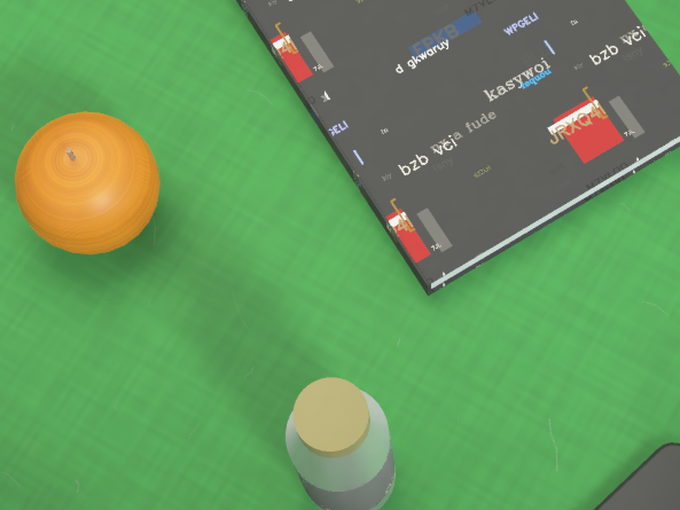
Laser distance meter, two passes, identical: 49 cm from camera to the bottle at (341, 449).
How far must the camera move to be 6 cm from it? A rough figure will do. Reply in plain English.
It works out to 43 cm.

